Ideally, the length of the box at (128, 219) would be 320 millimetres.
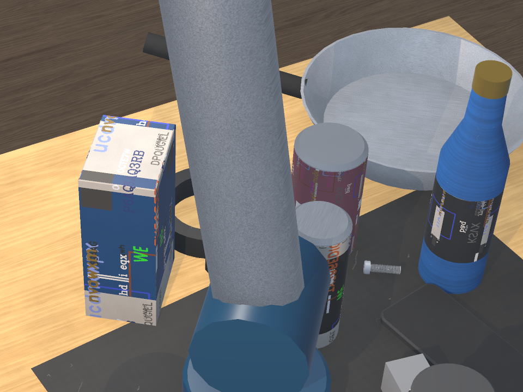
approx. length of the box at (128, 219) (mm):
181
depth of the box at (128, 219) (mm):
1053
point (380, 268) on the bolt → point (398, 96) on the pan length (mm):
267
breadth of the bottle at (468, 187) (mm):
58
